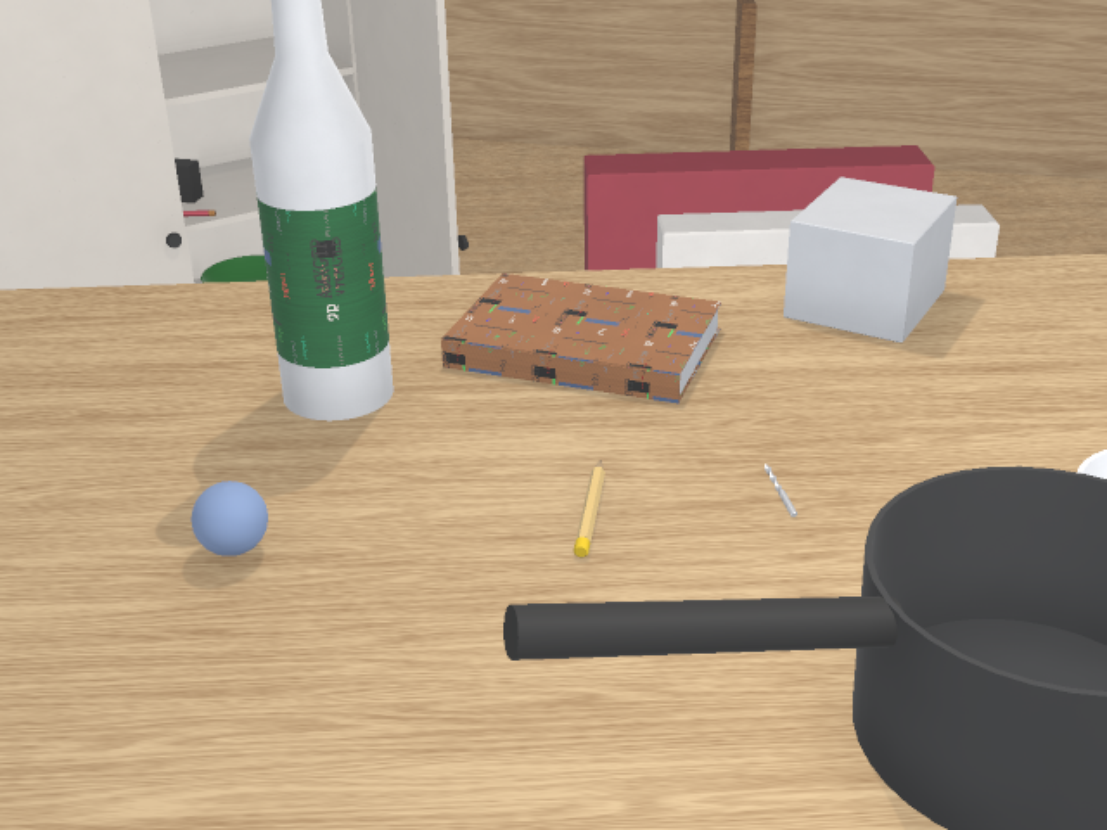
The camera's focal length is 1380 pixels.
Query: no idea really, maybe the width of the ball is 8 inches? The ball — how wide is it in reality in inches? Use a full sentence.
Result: For the ball, the width is 1.6 inches.
